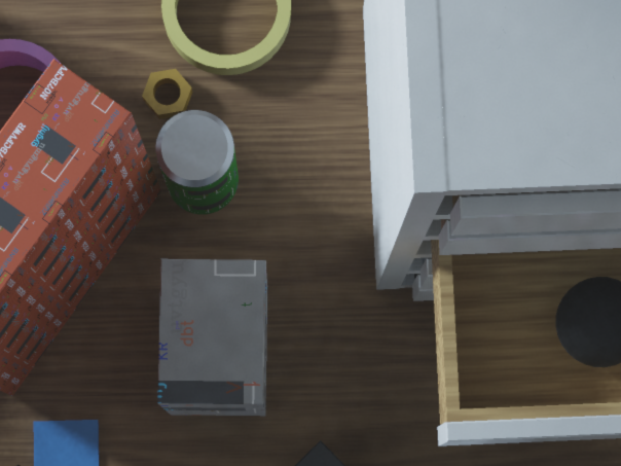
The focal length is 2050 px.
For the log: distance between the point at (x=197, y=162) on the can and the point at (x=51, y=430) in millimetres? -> 244
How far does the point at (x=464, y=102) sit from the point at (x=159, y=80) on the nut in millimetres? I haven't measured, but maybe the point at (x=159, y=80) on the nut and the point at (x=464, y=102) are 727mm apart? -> 485
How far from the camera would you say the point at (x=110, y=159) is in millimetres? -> 1258
